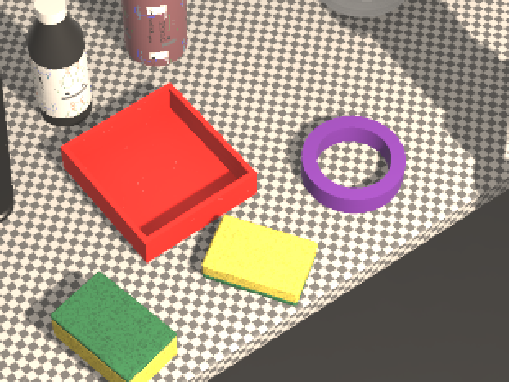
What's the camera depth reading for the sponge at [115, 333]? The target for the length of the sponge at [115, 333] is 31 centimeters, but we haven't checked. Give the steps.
Physical span ~ 10.8 cm
Edges: (70, 296), (158, 370)
Apparent span = sqrt((158 - 70)**2 + (370 - 296)**2) = 115 px
Focal length ~ 1310 px
Depth = focal length * physical span / apparent span = 1310 * 10.8 / 115 = 123.0 cm
